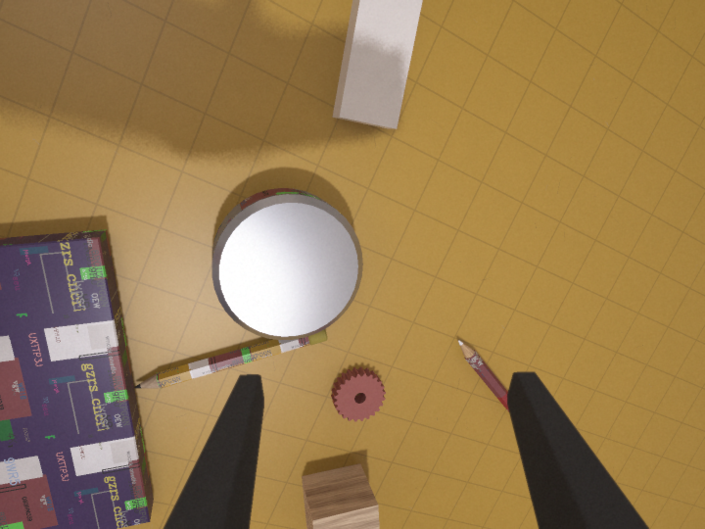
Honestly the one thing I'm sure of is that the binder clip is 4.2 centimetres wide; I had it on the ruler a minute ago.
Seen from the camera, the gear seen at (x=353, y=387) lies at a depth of 34.4 centimetres.
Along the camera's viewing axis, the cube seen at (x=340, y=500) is 34 centimetres out.
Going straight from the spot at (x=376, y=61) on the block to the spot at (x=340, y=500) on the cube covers 27.3 centimetres.
